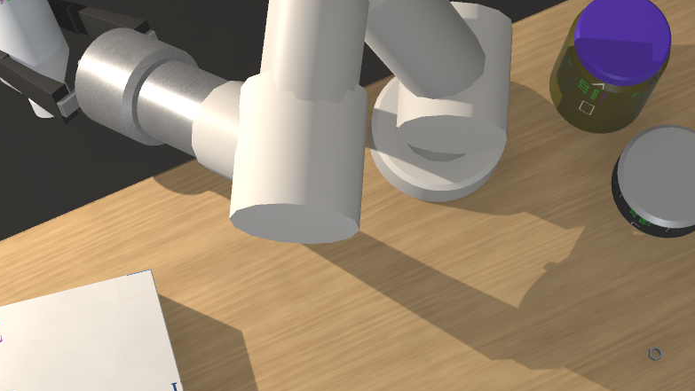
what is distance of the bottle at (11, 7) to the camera 1.53m, roughly.
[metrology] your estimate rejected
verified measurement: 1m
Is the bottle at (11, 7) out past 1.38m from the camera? no
